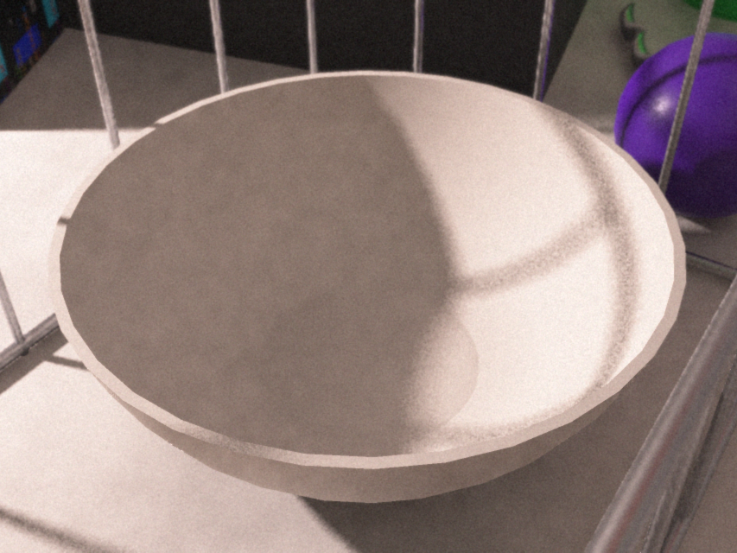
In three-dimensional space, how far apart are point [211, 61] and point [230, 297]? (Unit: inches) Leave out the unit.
7.4
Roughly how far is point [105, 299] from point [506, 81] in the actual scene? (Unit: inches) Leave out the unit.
8.8
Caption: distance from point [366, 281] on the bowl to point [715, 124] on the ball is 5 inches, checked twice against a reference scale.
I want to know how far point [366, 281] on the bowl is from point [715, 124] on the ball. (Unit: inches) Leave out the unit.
5
